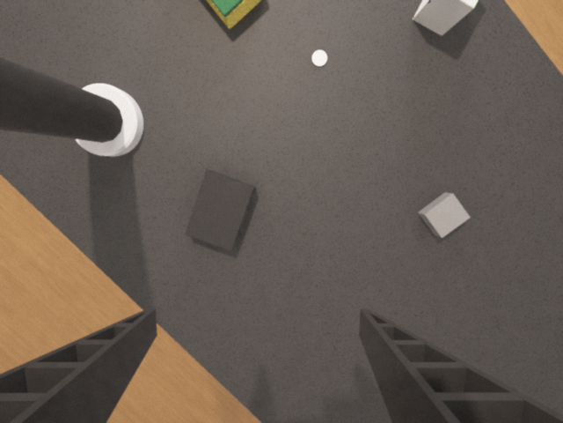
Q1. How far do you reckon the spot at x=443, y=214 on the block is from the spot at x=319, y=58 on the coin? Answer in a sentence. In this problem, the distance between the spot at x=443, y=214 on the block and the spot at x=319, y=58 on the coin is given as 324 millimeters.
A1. A string stretched from the spot at x=443, y=214 on the block to the spot at x=319, y=58 on the coin would measure 324 millimeters.

